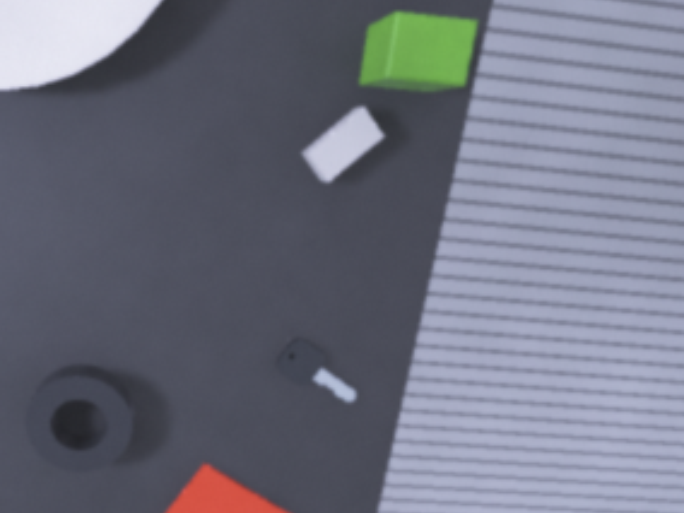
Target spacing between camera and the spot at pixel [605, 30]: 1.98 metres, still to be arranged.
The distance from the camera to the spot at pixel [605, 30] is 1.42 metres.
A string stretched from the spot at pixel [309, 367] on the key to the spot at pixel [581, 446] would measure 1.43 metres.
